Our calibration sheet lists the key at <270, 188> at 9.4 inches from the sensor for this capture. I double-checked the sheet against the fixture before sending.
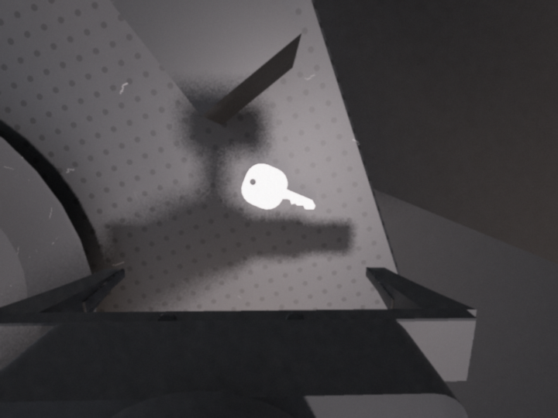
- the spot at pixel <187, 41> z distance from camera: 6.1 inches
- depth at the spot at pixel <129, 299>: 10.3 inches
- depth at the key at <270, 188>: 9.4 inches
